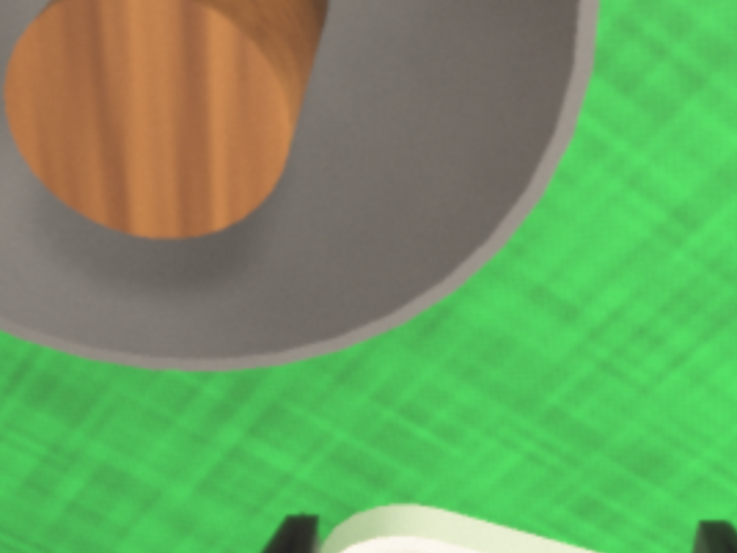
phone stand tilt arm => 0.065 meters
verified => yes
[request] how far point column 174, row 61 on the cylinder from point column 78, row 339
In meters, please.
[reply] Just about 0.07 meters.
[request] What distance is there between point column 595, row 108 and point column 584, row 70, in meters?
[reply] About 0.058 meters.
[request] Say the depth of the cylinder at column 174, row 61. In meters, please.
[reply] Depth: 0.166 meters.
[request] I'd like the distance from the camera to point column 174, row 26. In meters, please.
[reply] 0.162 meters from the camera.
